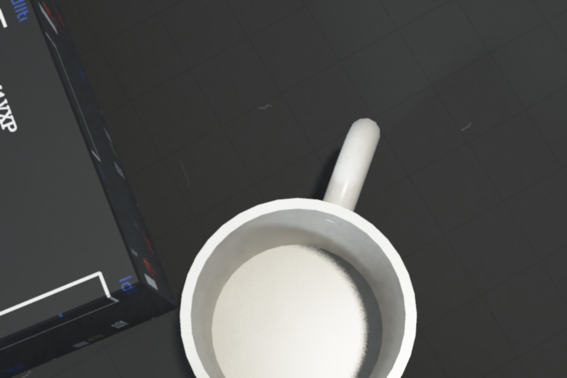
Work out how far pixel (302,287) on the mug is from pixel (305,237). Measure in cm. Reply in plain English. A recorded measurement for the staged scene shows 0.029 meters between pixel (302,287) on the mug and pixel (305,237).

In the real scene, pixel (302,287) on the mug and pixel (305,237) are separated by 2.9 centimetres, point to point.

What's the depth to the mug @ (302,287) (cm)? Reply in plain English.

The depth of the mug @ (302,287) is 41.8 centimetres.

